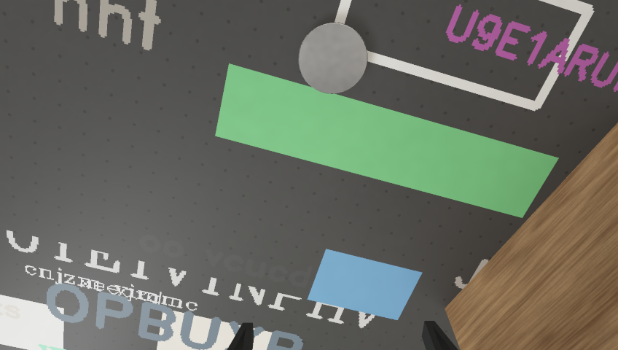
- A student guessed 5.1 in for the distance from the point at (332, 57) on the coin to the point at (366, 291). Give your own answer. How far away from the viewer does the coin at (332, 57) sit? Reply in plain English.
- Roughly 4.8 in from the viewpoint.
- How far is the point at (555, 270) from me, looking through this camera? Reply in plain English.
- 5 in.
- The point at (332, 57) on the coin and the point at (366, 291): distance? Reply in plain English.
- 3.7 in
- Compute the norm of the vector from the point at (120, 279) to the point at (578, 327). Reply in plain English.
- ~6.3 in
